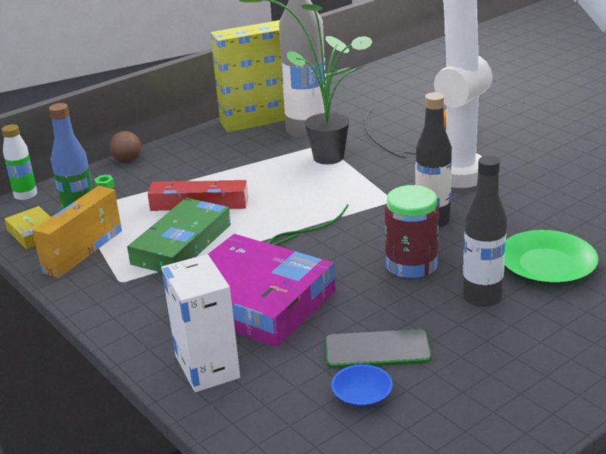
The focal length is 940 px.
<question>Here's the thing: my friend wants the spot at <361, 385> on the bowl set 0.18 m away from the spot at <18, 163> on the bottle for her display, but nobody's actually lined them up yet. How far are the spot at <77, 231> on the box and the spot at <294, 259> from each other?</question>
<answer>Taking depth into account, the spot at <77, 231> on the box and the spot at <294, 259> are 0.38 m apart.</answer>
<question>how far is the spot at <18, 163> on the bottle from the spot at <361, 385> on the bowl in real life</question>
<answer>The Euclidean distance from the spot at <361, 385> on the bowl to the spot at <18, 163> on the bottle measures 0.85 m.</answer>
